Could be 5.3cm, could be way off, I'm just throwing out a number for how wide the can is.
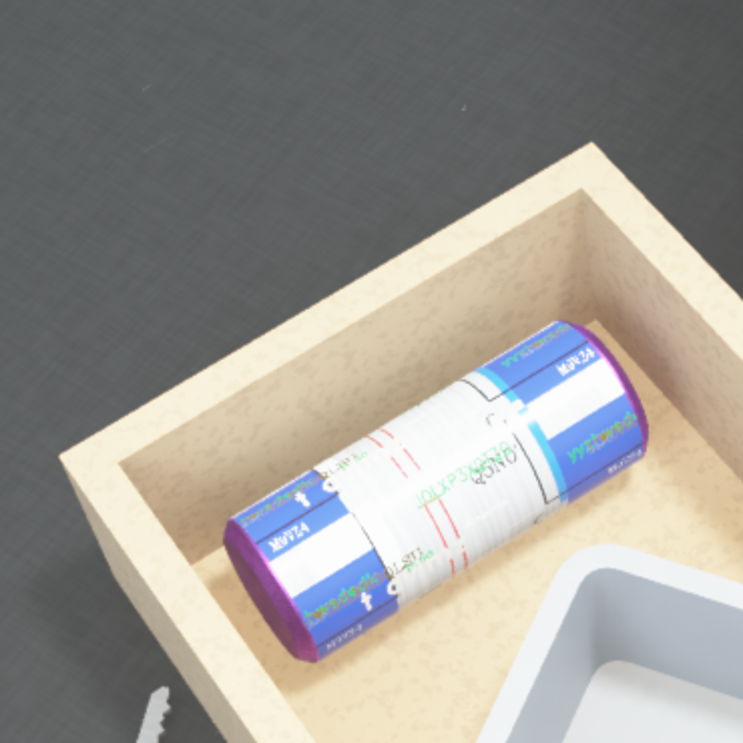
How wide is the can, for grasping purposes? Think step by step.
Depth ≈ 76.3 cm
Edges: (396, 419), (482, 557)
Size in pixels = √((482 - 396)² + (557 - 419)²) = 163 px
Focal length ≈ 2430 px
Actual size = depth · size in pixels / focal length = 76.3 · 163 / 2430 = 5.1 cm
